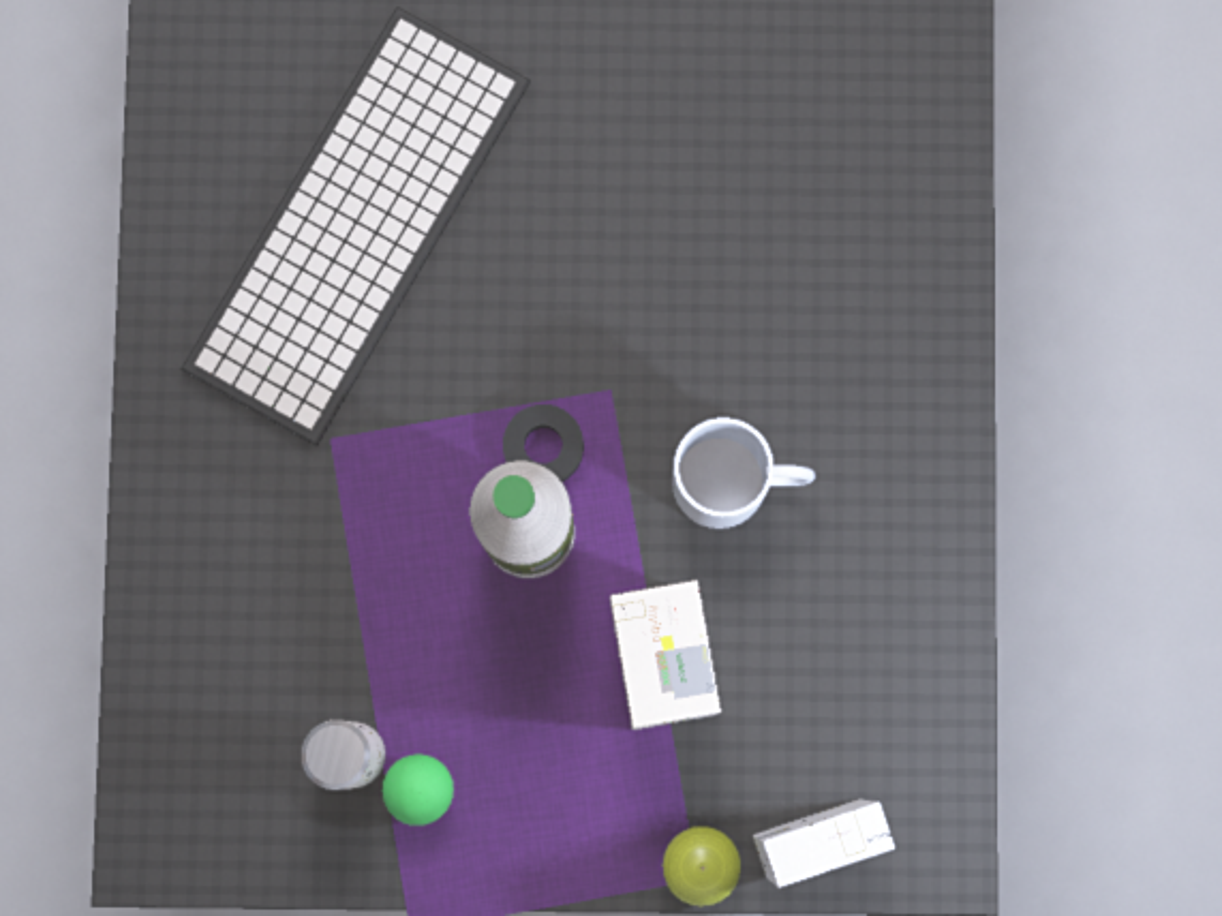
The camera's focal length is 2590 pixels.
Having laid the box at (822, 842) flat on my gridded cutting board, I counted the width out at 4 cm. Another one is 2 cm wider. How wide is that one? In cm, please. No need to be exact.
6

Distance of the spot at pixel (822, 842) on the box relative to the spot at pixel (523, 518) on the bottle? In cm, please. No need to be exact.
34

